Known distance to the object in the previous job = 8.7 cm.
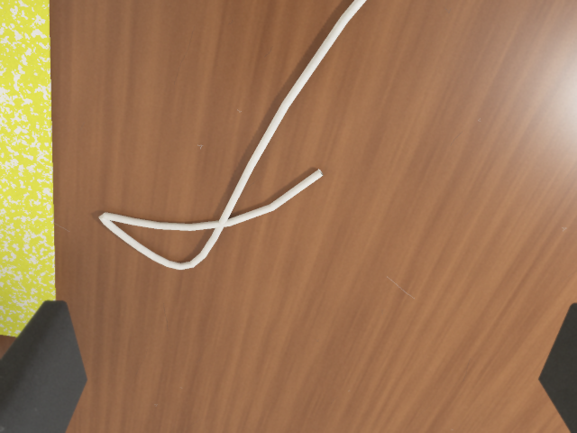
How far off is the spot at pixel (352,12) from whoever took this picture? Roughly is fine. approximately 16 cm
